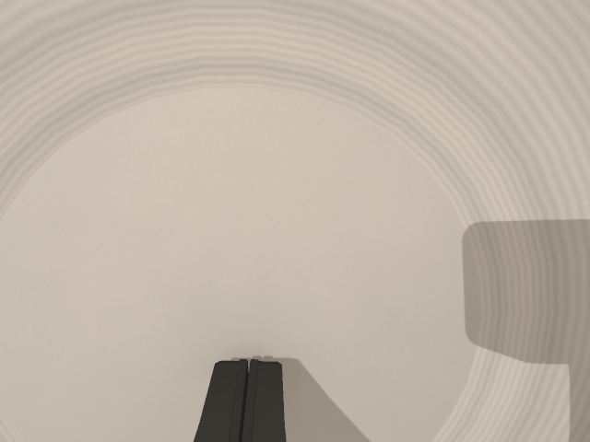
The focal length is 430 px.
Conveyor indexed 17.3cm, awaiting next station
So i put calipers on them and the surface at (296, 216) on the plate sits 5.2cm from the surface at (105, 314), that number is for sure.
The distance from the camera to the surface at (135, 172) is 9.5cm.
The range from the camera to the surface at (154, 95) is 9.1cm.
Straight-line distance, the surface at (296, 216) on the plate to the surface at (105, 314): 5.2cm.
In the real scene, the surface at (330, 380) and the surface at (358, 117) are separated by 6.9cm, point to point.
